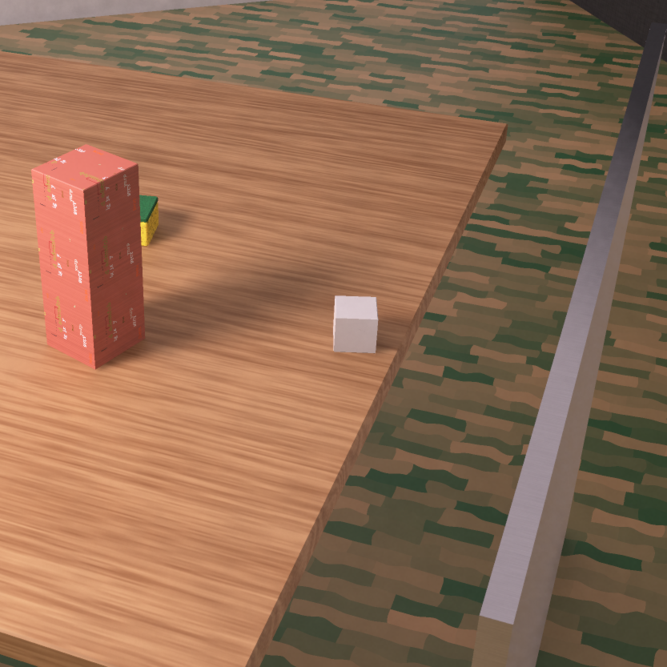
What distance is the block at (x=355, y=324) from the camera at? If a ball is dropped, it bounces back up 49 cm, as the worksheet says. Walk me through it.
True size ≈ 4.4 cm
Edge pixels: (333, 323), (377, 325)
Size in the image = √((377 − 333)² + (325 − 323)²) = 44 px
Focal length ≈ 1230 px
Distance from the camera = focal length × true size / size in the image = 1230 × 4.4 / 44 = 123.0 cm
